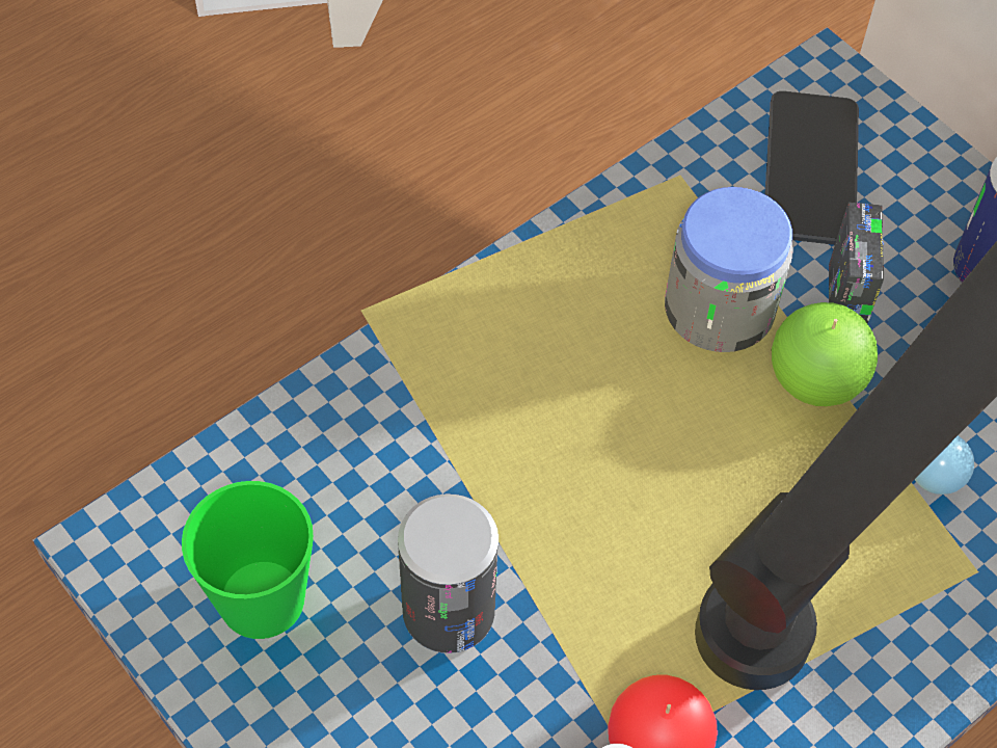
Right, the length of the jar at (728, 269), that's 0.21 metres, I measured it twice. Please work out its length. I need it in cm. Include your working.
Real size = 21.0 cm, as given
So the length is 21.0 cm.
